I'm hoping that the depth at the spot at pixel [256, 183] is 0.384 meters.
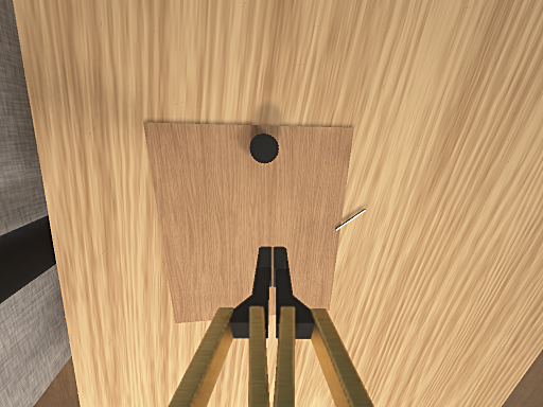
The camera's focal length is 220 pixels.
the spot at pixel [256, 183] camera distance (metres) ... 0.282
